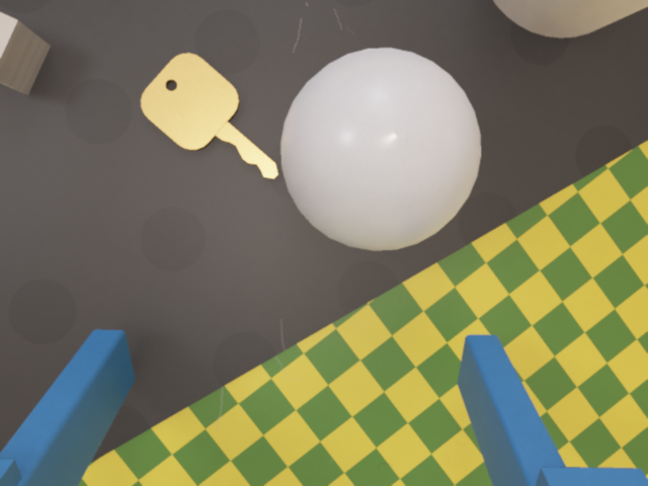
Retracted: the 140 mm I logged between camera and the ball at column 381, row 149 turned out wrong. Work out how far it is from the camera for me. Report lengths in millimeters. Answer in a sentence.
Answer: It's 107 mm away.
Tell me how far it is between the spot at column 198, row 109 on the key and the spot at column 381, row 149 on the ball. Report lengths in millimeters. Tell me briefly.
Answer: ~78 mm
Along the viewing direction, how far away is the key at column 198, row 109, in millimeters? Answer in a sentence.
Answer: It's about 157 mm away.
